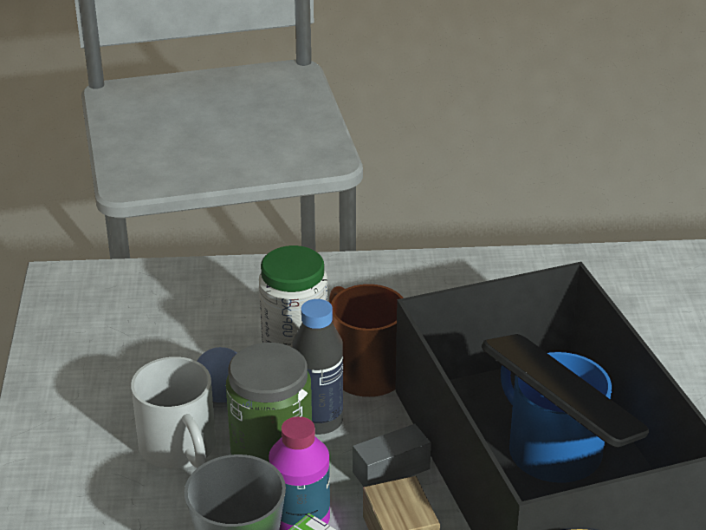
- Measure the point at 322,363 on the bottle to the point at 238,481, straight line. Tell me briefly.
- About 0.15 m, straight-line.
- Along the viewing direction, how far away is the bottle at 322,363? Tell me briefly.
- The depth is 1.43 m.
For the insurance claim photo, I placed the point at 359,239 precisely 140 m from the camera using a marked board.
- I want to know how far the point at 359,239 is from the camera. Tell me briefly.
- 140 m can't be right. It looks like about 3.06 m.
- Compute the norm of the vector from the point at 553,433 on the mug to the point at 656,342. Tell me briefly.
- Estimated: 0.26 m.
